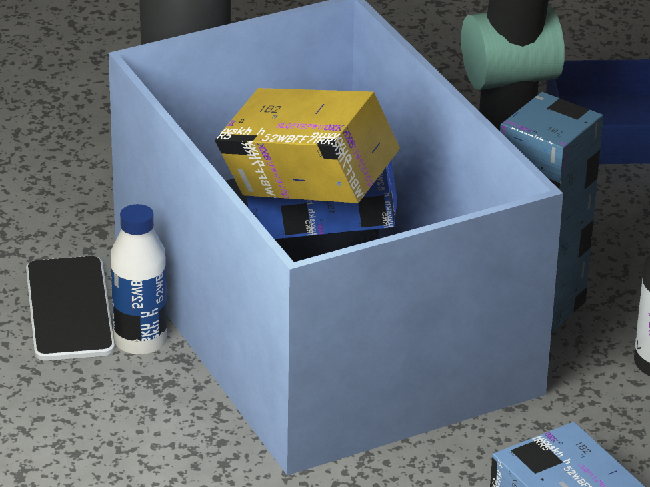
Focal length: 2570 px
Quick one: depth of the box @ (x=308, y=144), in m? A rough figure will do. 2.2 m
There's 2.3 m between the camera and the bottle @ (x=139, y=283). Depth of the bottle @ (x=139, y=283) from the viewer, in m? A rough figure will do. 2.3 m
